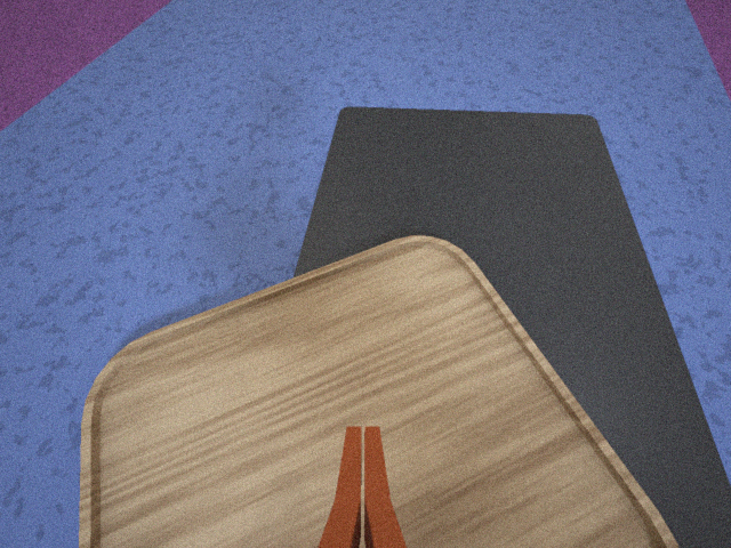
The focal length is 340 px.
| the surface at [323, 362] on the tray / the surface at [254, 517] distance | 0.086 meters |
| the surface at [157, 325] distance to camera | 0.239 meters |
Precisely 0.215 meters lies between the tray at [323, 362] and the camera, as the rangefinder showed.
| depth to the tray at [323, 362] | 0.215 meters |
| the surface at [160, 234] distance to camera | 0.283 meters |
